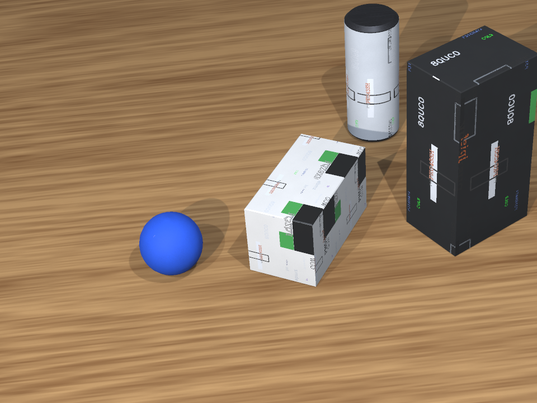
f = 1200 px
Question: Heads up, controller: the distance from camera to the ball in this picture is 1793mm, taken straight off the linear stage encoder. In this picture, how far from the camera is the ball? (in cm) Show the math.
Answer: Depth ≈ 179.3 cm, as given
There's nothing to calculate: the depth is 179.3 cm.
